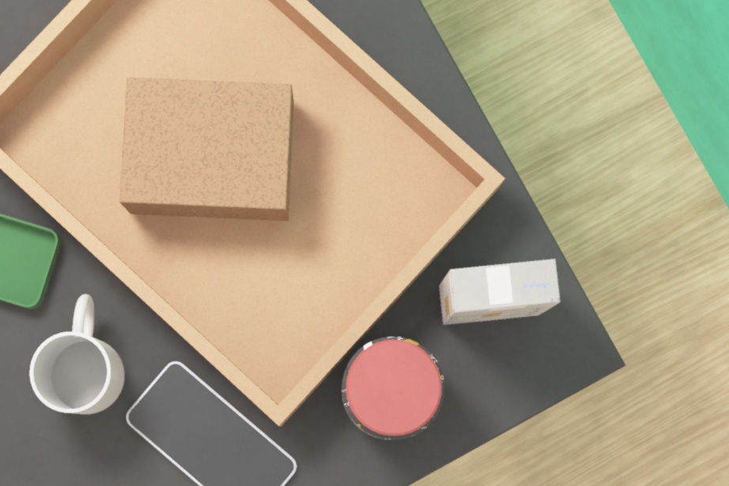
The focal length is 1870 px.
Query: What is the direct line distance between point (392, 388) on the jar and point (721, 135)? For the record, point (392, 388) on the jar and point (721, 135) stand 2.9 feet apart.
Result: 2.9 feet.
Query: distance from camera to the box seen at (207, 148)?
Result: 5.5 feet.
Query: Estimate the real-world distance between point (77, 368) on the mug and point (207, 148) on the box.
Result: 0.8 feet.
